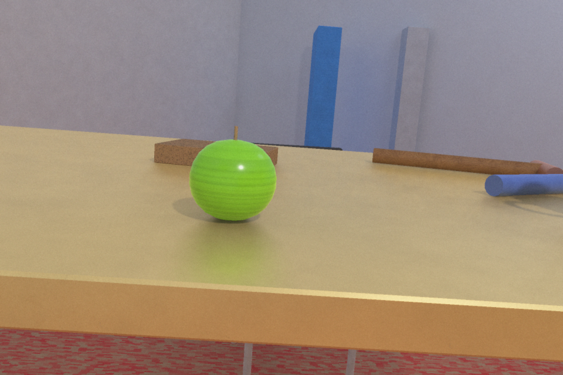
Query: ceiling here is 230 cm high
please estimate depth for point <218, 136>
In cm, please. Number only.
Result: 430.2
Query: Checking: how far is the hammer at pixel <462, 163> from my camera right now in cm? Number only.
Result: 78.1
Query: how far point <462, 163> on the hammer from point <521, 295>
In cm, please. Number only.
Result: 56
